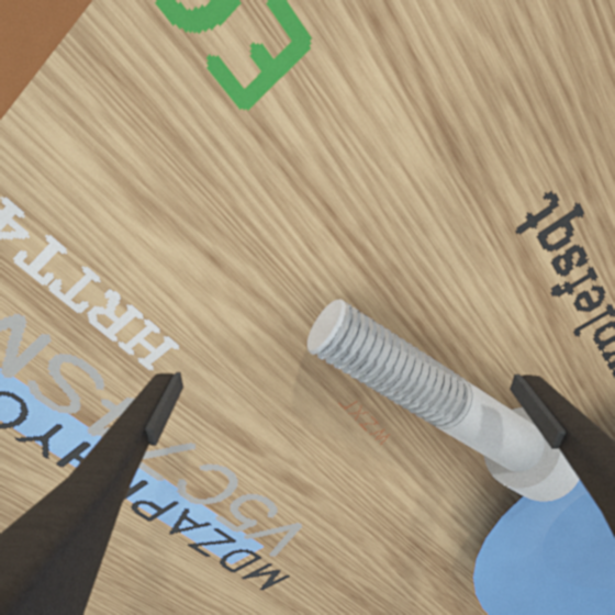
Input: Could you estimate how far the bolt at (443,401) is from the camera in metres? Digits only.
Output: 0.12
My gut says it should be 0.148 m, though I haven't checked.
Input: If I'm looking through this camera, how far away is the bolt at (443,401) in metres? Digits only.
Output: 0.12
